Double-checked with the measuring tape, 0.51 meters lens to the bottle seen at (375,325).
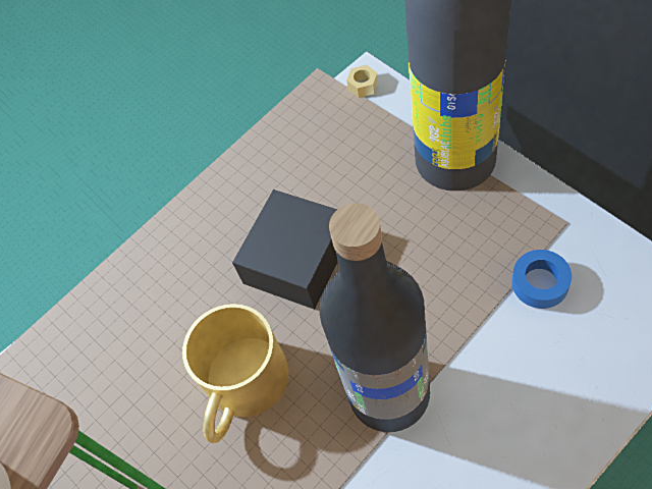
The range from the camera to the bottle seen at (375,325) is 0.51 meters.
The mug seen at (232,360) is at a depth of 0.74 meters.
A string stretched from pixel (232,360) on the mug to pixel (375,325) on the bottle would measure 0.27 meters.
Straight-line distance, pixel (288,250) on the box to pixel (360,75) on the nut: 0.27 meters.
